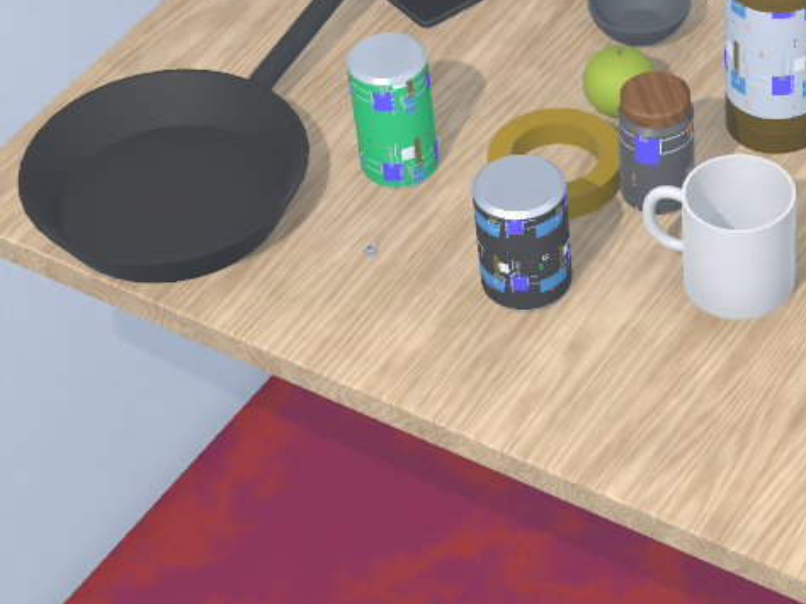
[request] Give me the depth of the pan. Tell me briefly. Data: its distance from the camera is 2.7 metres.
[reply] 2.7 metres, going by the figure you gave.
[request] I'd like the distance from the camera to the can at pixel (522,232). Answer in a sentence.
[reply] It's 2.47 metres away.
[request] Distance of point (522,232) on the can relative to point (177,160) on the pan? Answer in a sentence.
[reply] It comes to 0.45 metres.
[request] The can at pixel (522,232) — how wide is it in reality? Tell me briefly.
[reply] 0.09 metres wide.
